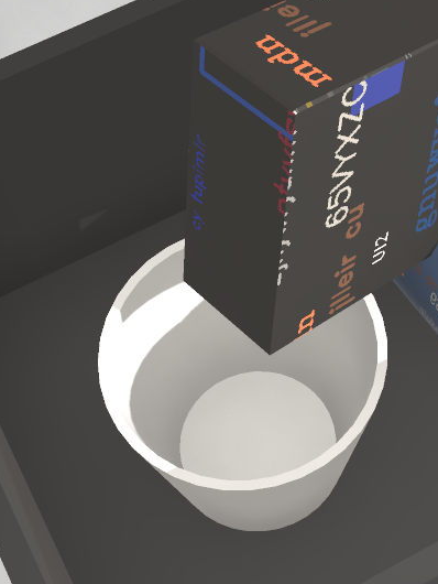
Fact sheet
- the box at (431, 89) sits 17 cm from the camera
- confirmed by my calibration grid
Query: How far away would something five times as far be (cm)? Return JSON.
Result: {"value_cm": 85}
